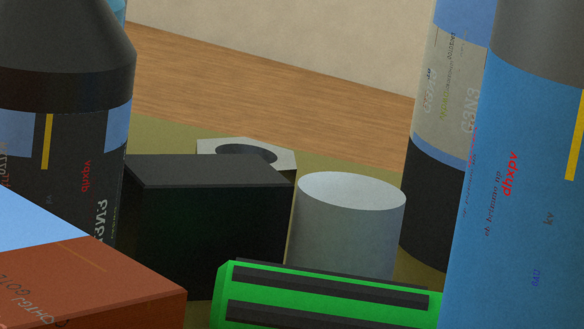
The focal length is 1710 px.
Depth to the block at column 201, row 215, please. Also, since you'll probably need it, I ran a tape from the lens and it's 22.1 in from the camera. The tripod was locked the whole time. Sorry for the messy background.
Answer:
22.1 in.
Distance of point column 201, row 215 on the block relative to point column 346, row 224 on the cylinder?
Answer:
1.9 in.
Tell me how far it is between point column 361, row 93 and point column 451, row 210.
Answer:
139 in.
